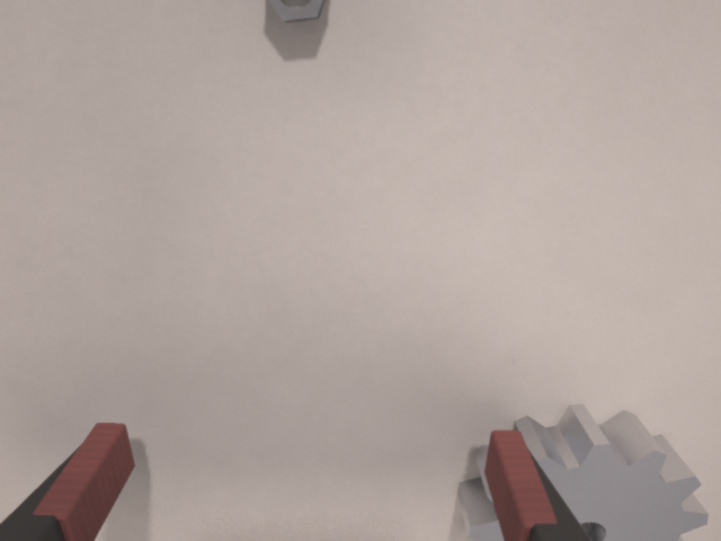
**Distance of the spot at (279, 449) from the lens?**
Its depth is about 122 mm.

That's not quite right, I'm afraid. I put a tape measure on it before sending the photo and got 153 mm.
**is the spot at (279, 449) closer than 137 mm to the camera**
no

